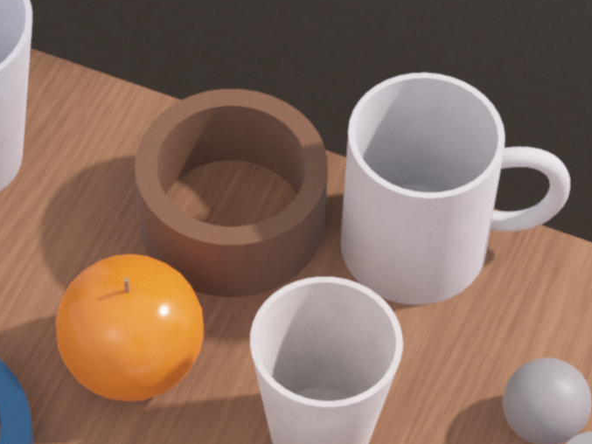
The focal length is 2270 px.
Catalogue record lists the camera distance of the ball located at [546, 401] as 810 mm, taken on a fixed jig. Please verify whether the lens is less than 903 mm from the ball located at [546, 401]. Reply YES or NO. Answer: YES
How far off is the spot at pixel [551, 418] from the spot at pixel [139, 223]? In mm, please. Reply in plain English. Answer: It comes to 178 mm.
